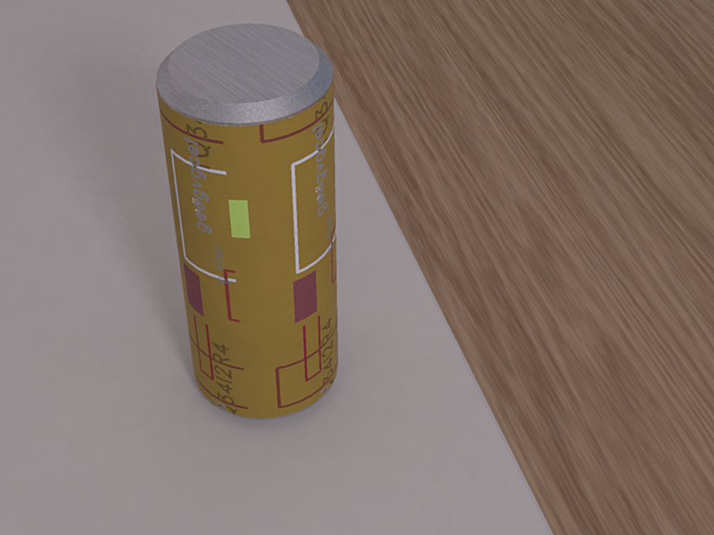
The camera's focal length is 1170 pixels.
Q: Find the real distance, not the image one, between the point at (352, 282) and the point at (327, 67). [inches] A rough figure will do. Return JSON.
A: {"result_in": 6}
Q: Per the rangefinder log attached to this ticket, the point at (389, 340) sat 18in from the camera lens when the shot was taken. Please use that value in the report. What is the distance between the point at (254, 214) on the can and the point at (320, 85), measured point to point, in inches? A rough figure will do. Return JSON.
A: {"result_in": 2}
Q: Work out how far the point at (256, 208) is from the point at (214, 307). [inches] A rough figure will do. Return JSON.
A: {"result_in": 2}
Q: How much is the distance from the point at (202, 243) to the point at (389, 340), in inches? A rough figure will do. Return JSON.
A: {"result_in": 4}
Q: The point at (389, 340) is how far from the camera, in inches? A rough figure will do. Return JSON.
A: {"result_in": 18}
